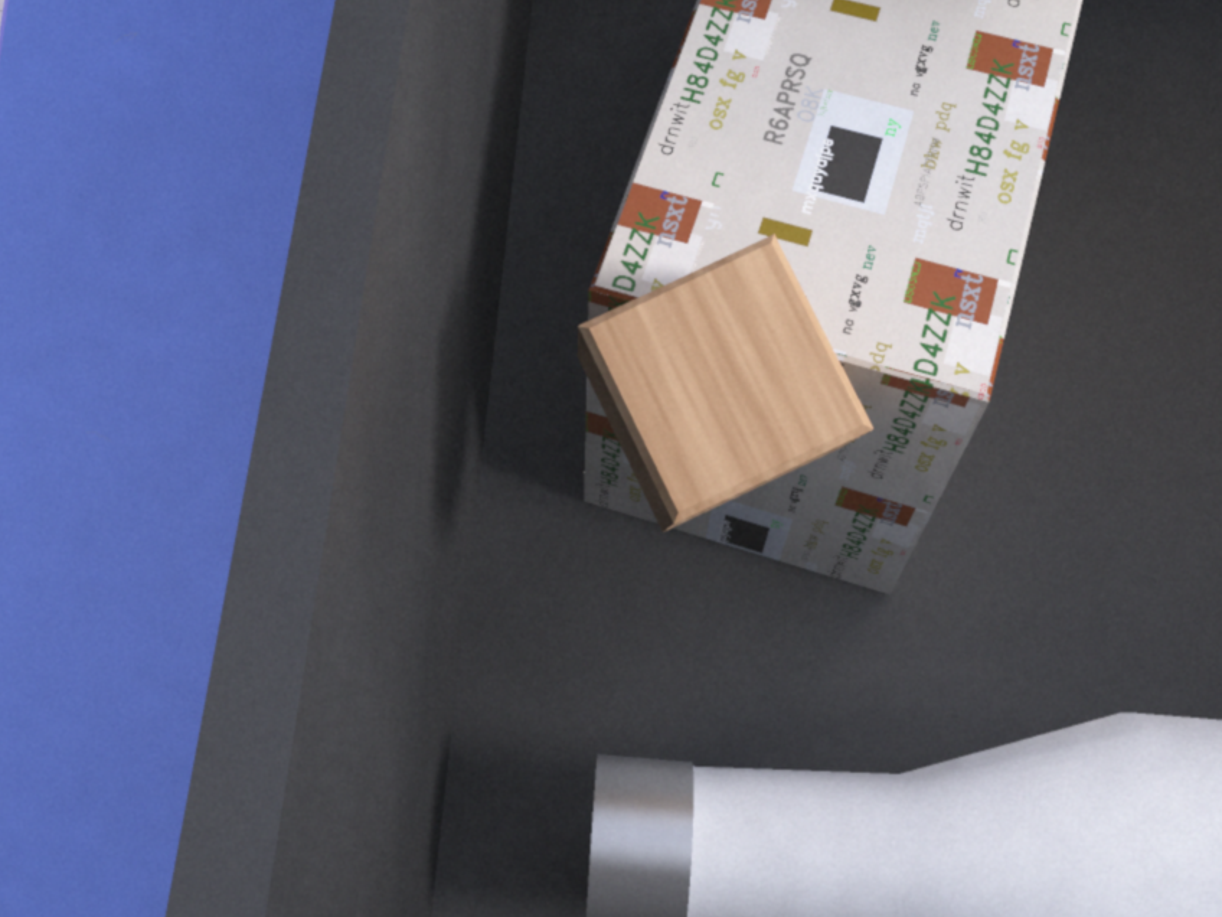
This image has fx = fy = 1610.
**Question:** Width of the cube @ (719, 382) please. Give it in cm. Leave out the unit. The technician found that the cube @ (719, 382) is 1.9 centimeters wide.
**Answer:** 1.9

